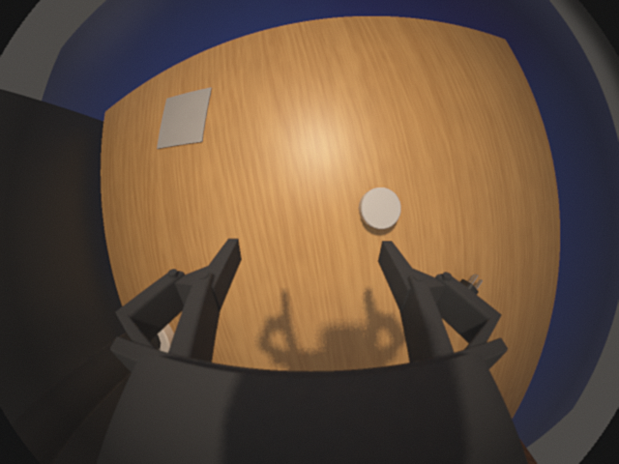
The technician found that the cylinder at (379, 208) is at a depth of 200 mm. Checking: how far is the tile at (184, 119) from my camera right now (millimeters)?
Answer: 225
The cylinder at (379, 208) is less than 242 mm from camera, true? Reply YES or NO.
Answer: YES.
